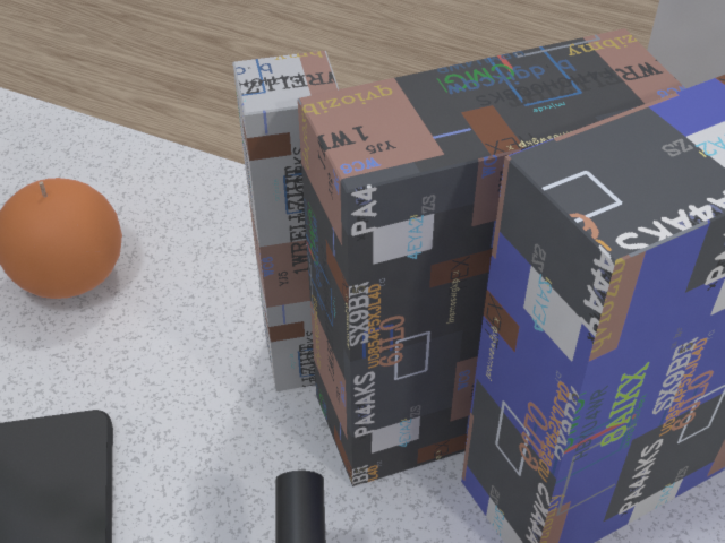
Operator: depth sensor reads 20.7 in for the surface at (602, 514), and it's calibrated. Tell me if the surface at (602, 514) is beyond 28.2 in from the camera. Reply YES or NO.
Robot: NO
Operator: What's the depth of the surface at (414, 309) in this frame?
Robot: 18.8 in
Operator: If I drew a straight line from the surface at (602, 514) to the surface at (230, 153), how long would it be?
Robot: 61.6 in
